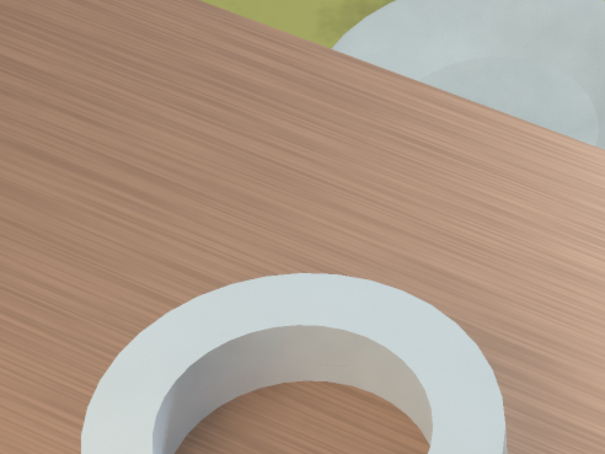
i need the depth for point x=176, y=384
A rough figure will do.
83 cm.
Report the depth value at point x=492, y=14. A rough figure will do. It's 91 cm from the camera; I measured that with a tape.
91 cm.
